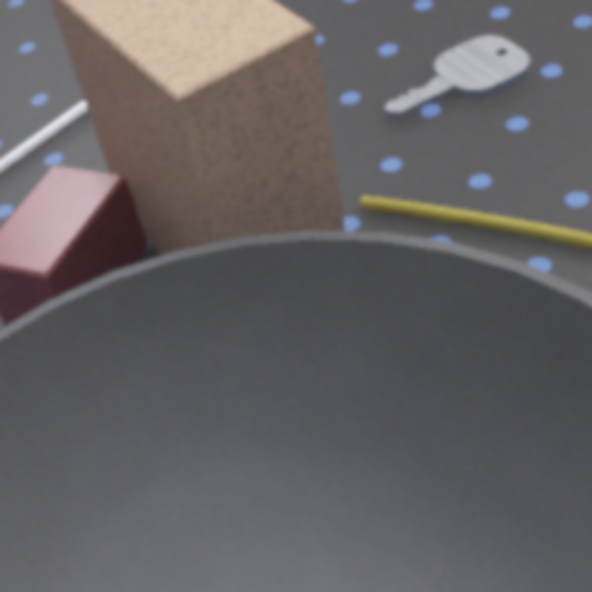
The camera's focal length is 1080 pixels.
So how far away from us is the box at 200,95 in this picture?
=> 24.7 cm
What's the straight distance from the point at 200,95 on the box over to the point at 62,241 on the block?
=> 7.2 cm
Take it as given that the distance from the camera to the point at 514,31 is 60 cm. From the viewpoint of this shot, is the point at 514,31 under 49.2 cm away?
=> no
